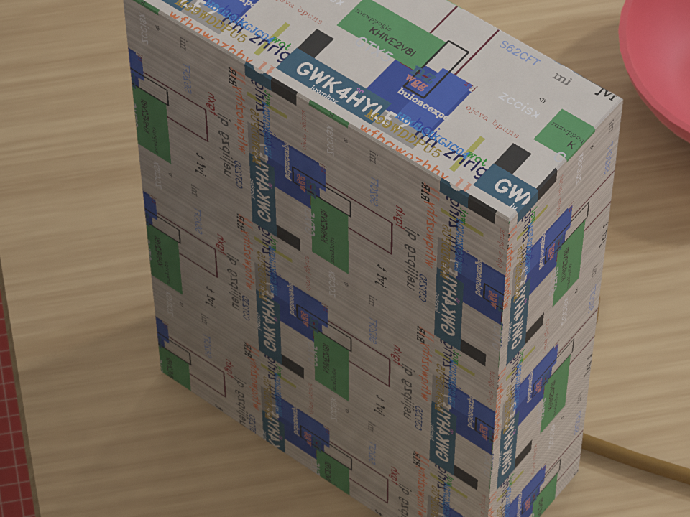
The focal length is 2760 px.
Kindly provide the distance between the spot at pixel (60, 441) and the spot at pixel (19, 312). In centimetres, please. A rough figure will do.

The distance is about 6 cm.

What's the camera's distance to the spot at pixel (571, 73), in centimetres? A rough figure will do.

I'd estimate 85 cm.

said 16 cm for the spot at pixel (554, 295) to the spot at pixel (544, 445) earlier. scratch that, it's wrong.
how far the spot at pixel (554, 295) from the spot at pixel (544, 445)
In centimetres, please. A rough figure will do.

Estimated: 9 cm.

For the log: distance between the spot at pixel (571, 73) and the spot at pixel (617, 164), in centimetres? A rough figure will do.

Approximately 26 cm.

